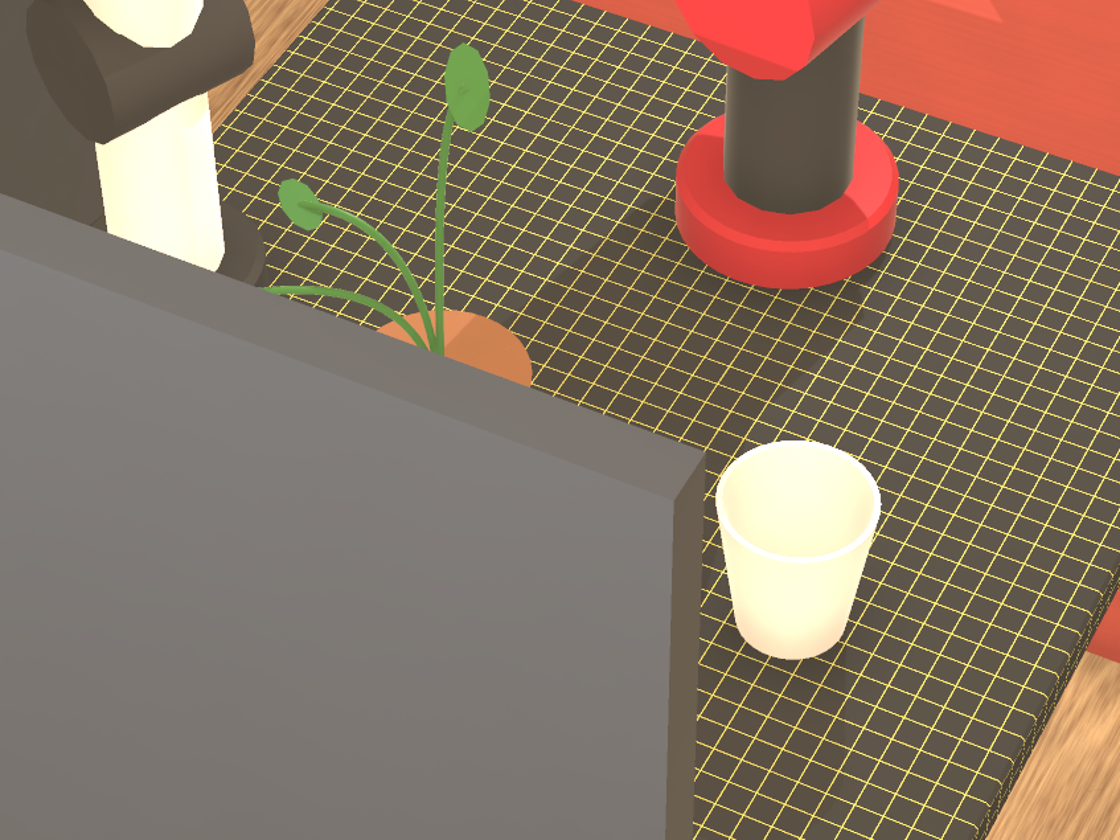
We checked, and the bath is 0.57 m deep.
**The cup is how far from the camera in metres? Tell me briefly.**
About 1.63 m.

